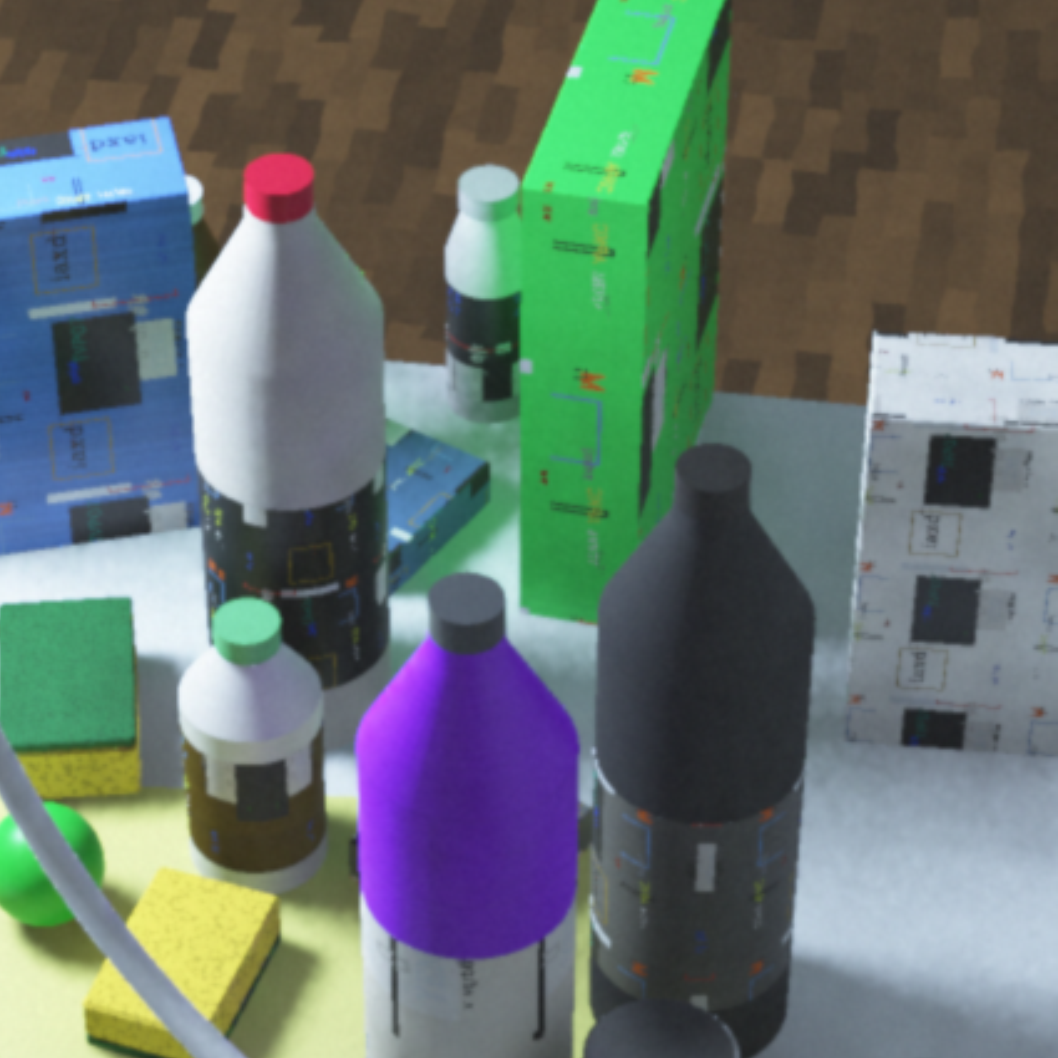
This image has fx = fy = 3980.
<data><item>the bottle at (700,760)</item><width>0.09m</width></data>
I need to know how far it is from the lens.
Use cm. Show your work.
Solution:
True size ≈ 9.0 cm (from the question)
Opposite edges: (596, 743), (804, 758)
Apparent size = √((804 - 596)² + (758 - 743)²) = 209 px
Distance from the camera = focal length · true size / apparent size = 3980 · 9.0 / 209 = 171.4 cm
